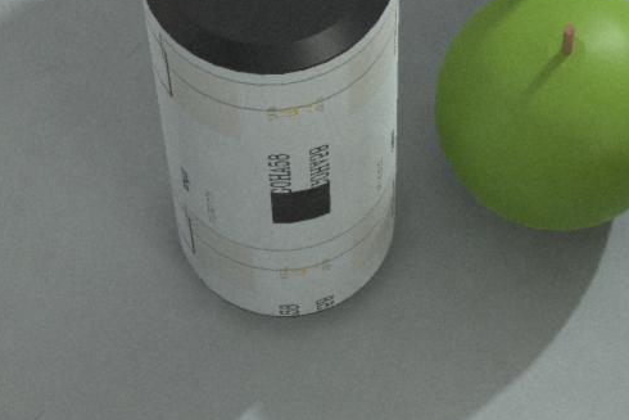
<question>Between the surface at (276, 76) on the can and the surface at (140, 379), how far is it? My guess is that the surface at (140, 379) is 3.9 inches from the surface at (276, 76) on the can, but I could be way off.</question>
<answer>Close to 5.3 inches.</answer>
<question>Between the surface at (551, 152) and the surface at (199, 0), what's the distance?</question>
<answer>That's roughly 4.6 inches.</answer>
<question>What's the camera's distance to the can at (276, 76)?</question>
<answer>It's 21.8 inches away.</answer>
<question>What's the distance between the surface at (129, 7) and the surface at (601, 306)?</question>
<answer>Roughly 5.7 inches.</answer>
